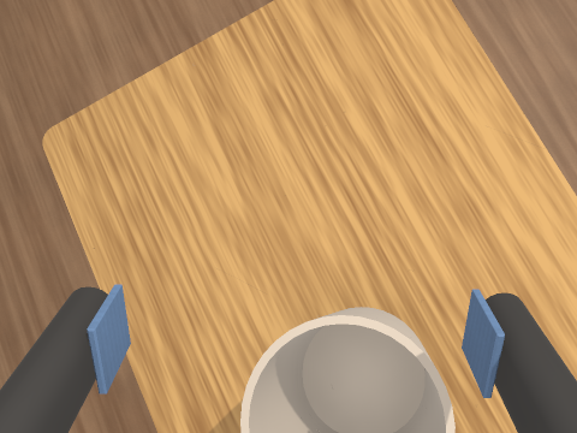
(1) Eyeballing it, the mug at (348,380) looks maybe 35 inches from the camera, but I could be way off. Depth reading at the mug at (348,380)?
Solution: 11.1 inches
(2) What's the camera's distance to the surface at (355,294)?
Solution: 11.5 inches
